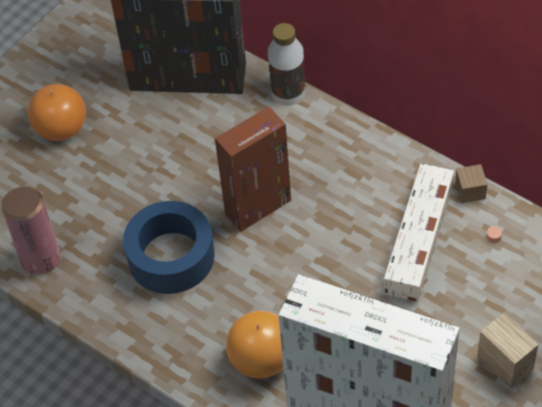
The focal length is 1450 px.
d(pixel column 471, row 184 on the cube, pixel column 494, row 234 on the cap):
0.08m
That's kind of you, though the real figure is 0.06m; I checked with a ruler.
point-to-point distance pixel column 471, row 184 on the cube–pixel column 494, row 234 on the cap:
0.06m
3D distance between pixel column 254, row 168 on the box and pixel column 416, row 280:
0.2m
